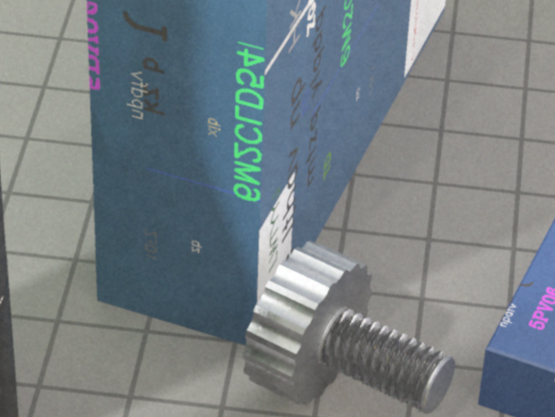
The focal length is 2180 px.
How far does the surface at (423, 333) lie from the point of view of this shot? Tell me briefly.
I'd say 28 inches.
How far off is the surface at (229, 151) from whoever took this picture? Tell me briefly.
I'd estimate 25.6 inches.
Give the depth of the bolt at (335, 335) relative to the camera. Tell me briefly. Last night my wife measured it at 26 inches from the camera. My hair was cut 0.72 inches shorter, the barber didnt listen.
The depth is 26 inches.
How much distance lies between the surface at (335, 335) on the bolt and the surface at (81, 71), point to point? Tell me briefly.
I get 7.3 inches.
